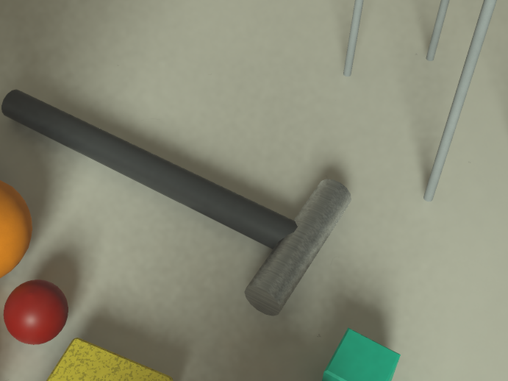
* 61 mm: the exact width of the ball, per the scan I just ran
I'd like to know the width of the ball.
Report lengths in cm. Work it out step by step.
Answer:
Actual span = 6.1 cm (from the question)
No estimate is needed, so the answer is 6.1 cm.
